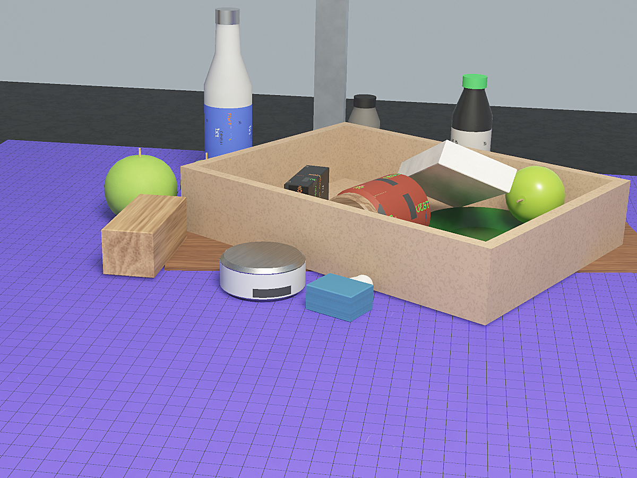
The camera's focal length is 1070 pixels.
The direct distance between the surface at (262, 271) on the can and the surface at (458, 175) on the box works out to 243mm.
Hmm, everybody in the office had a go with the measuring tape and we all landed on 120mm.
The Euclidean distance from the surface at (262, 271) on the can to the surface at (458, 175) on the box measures 120mm.
